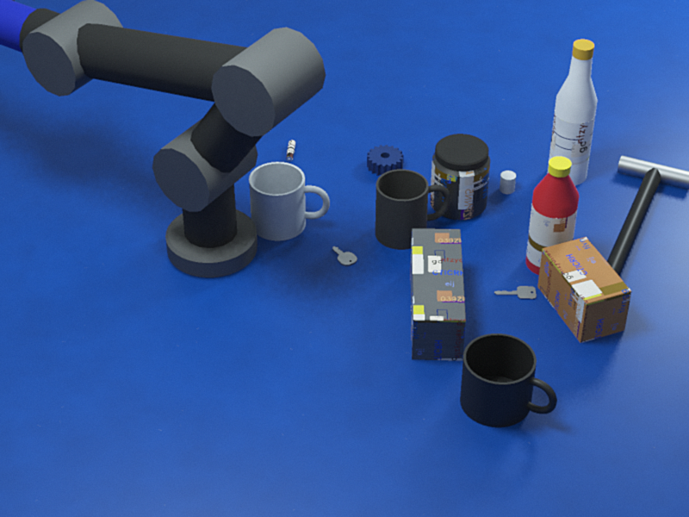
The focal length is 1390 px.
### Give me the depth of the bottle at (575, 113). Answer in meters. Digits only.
2.03

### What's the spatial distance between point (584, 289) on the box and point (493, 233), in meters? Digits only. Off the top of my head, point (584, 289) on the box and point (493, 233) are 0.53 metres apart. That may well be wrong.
0.24

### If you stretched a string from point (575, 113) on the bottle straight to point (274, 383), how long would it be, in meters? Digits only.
0.62

